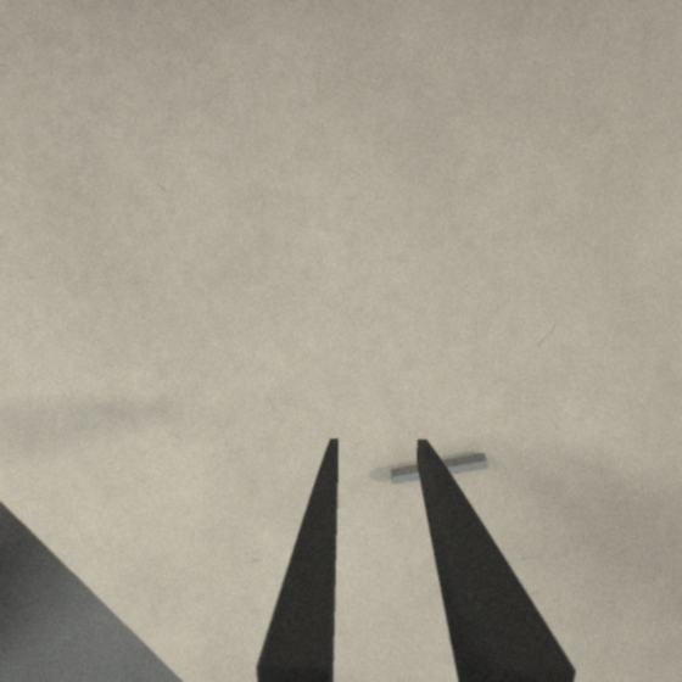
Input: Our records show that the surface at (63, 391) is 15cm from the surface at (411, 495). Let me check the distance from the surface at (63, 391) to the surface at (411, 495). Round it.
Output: 15cm
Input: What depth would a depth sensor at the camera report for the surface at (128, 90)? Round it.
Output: 16cm
